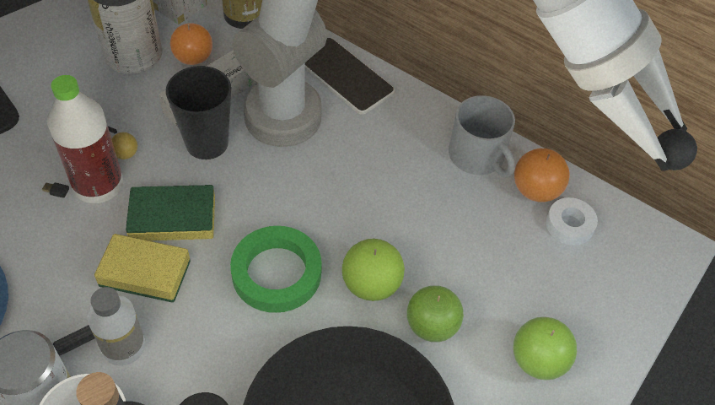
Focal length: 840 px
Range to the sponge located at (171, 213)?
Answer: approximately 1101 mm
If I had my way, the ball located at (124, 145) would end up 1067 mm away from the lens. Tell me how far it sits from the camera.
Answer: approximately 1154 mm
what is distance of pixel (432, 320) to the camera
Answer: approximately 992 mm
